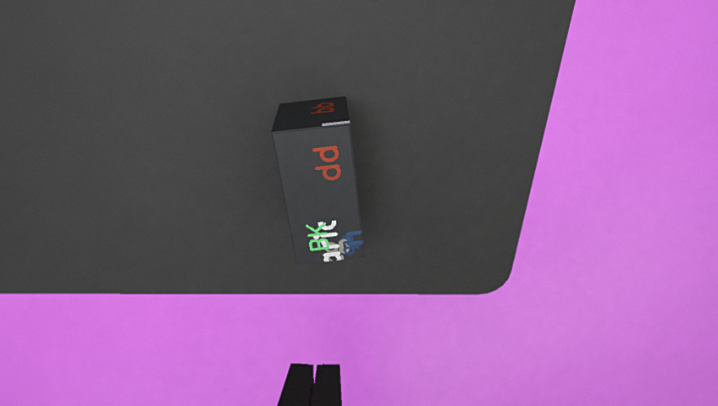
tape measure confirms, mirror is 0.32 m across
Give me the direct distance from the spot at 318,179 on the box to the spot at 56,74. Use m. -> 0.13
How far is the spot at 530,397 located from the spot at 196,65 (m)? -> 0.3
